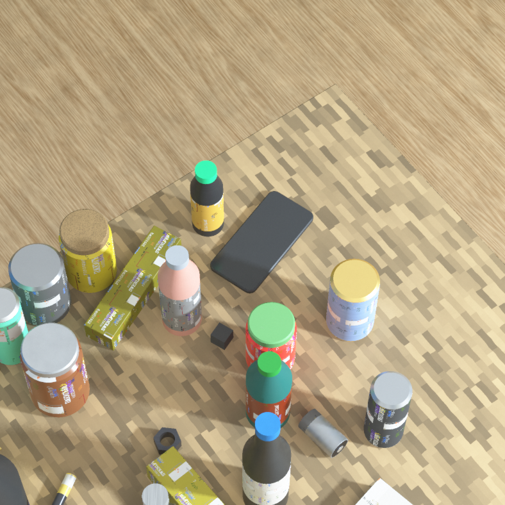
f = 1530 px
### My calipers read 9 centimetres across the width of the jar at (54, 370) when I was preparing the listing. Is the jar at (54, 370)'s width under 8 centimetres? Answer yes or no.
no

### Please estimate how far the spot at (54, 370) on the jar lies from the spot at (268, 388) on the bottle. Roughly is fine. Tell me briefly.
Straight line: 32 centimetres.

